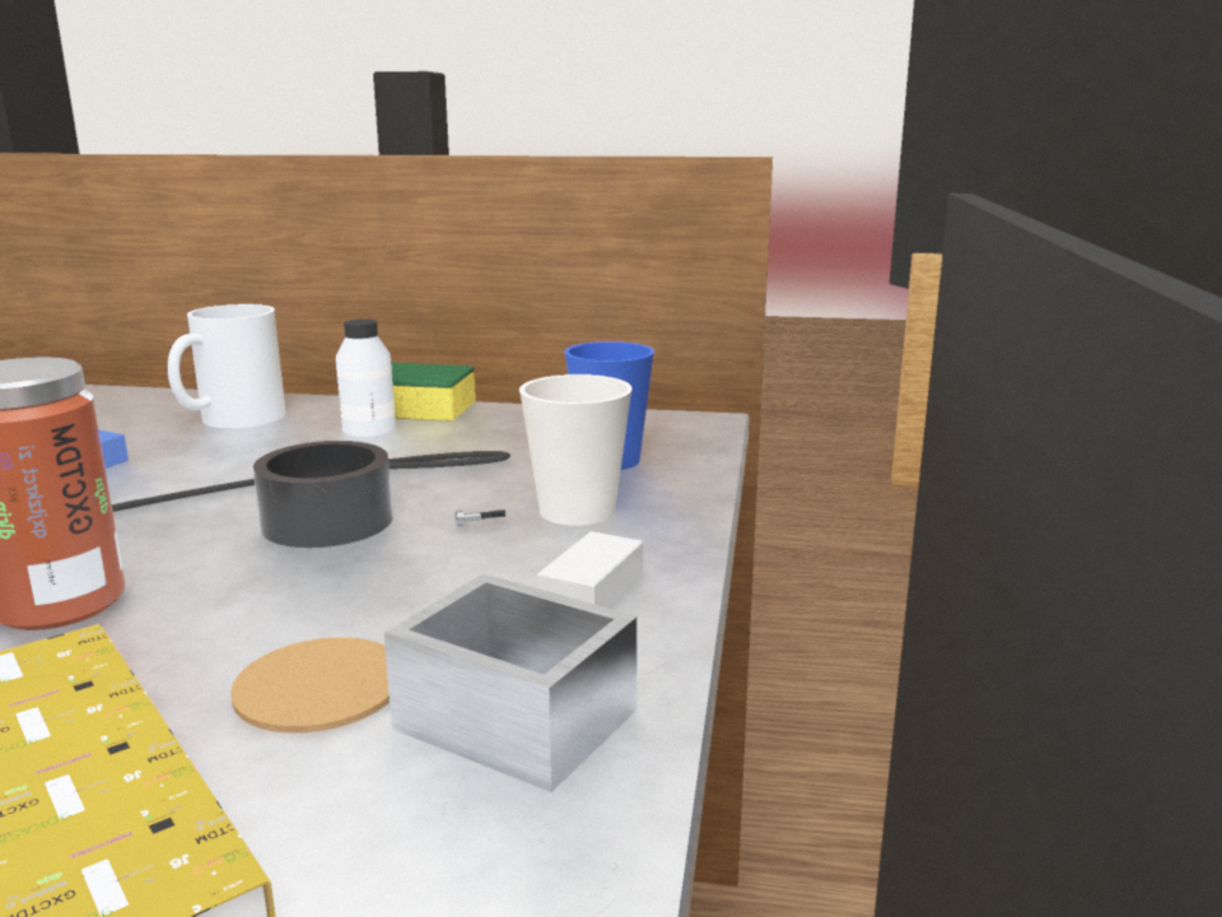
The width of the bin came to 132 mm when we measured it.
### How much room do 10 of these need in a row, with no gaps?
1320 mm.

